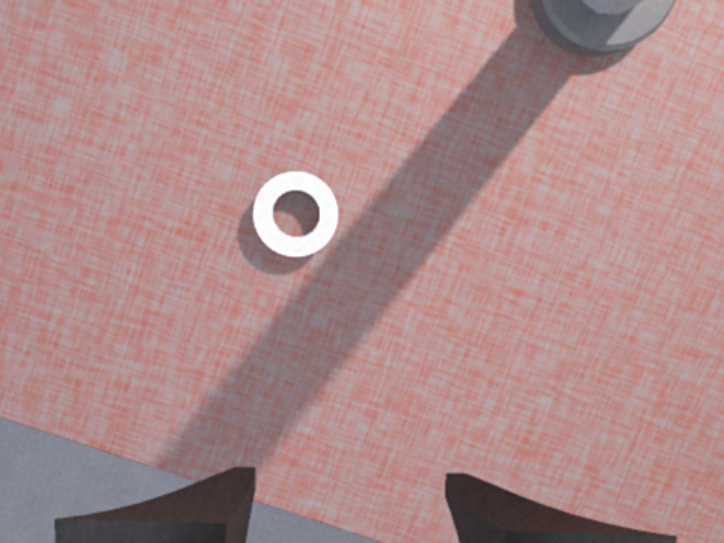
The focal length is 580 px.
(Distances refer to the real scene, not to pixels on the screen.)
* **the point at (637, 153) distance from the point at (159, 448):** 38.9 cm
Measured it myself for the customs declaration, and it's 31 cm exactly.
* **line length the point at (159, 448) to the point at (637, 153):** 31 cm
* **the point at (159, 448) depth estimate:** 32.3 cm
